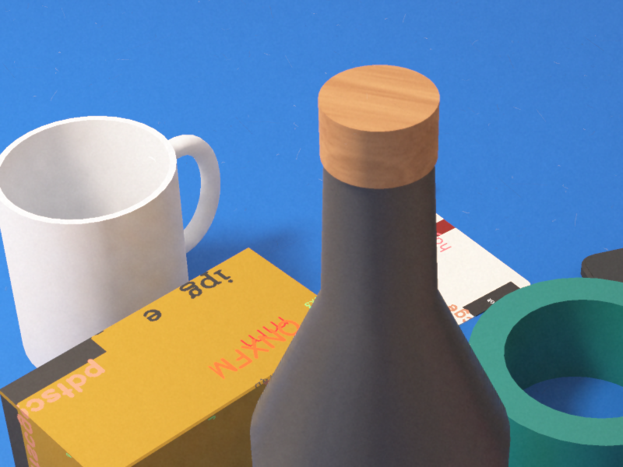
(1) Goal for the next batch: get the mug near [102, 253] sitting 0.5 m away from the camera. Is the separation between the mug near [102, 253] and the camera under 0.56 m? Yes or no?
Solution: no
